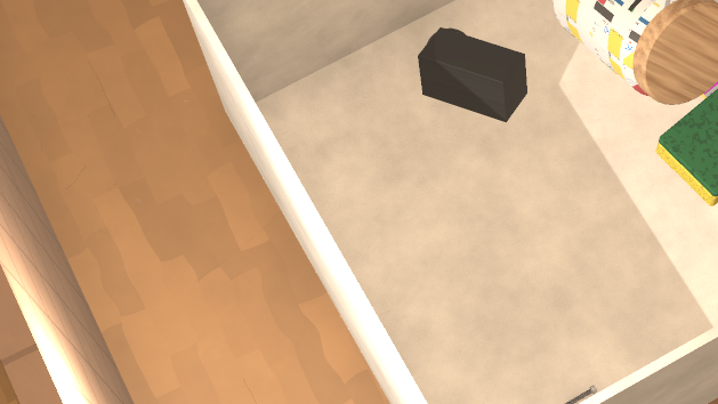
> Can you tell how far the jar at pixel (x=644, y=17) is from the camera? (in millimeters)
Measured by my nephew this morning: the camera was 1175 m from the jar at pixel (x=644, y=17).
About 1175 millimetres, going by the photo. Is 1175 m a typo?
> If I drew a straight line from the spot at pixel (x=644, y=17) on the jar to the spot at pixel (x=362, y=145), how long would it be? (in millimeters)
306 millimetres
